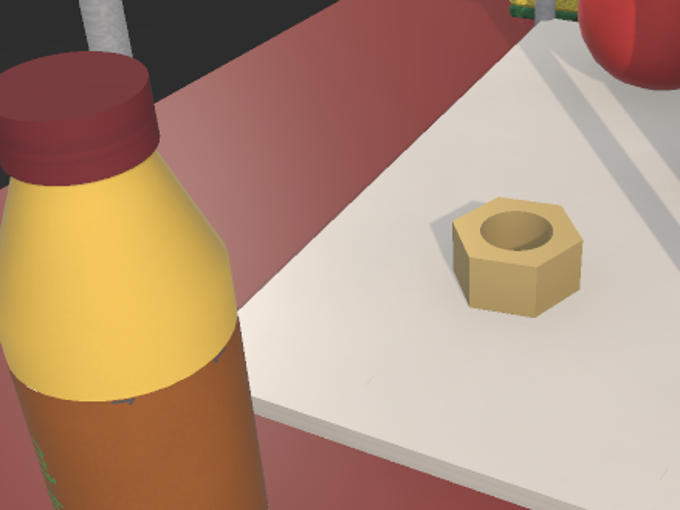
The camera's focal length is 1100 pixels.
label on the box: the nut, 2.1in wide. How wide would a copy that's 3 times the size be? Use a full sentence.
Going by the figure you gave, it's 6.3in.

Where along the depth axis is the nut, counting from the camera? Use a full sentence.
The distance from the camera to the nut is 17.2in.

